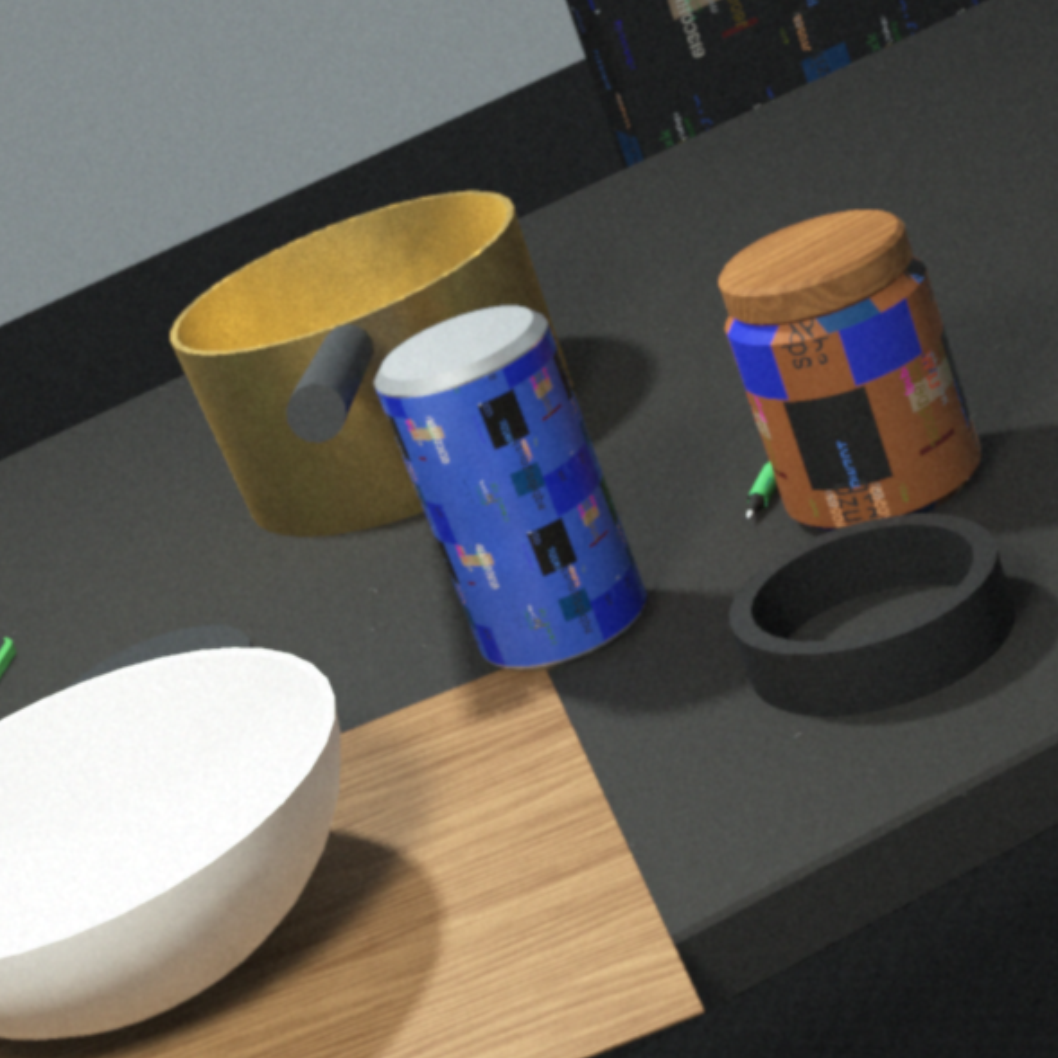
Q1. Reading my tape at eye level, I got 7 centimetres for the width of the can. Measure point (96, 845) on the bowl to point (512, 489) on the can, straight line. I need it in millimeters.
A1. 213

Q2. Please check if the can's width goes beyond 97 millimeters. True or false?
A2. False.

